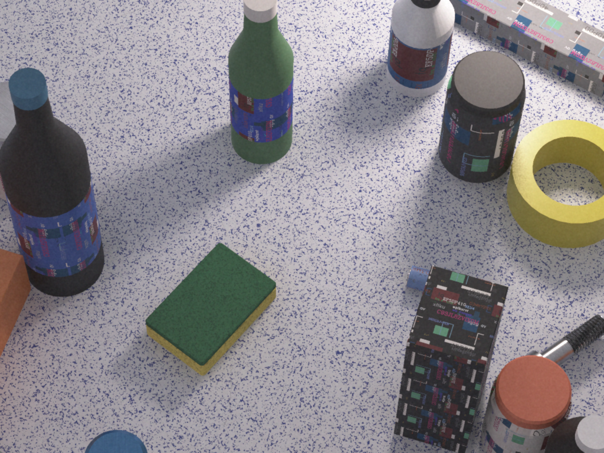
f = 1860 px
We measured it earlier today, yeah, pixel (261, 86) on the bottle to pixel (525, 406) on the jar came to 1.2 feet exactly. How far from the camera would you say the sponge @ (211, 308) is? 5.4 feet
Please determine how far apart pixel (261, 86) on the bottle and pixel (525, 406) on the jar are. 1.2 feet
